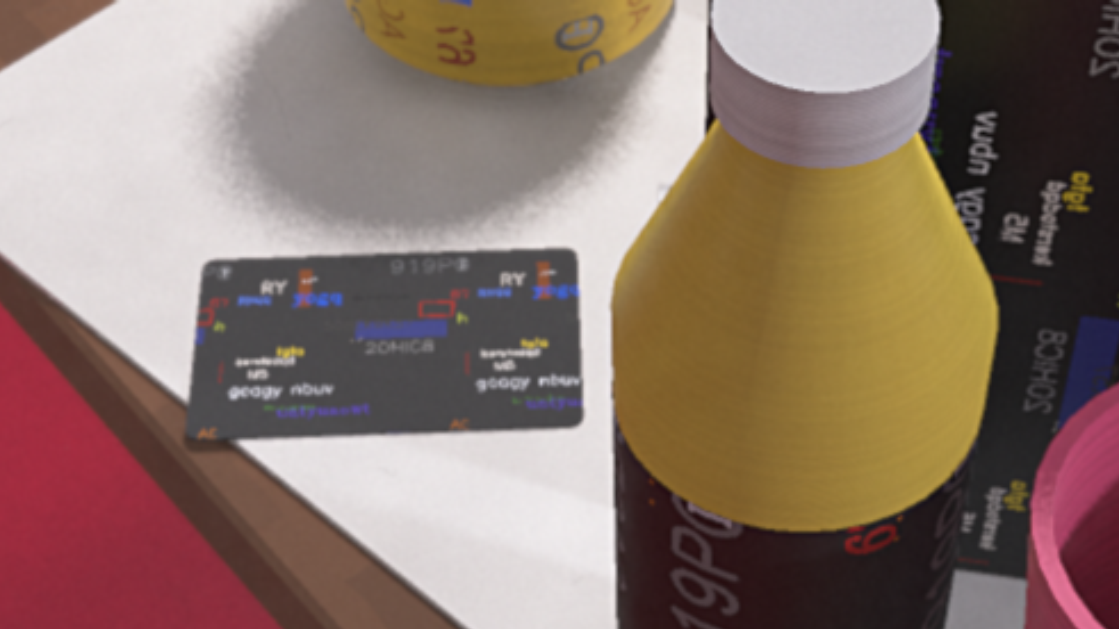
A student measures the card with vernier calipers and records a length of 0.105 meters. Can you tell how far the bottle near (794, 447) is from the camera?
That's 0.403 meters.
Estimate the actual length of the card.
Using the given value, 0.105 meters.
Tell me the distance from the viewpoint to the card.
Depth: 0.627 meters.
